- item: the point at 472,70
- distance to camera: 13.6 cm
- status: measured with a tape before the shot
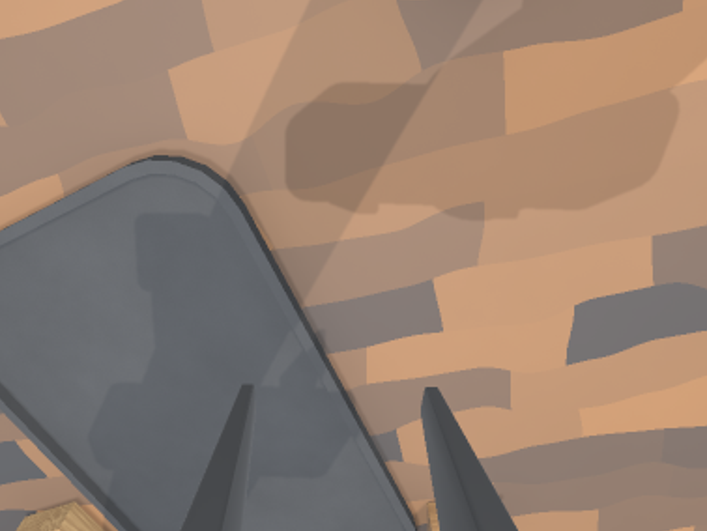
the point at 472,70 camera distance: 13.6 cm
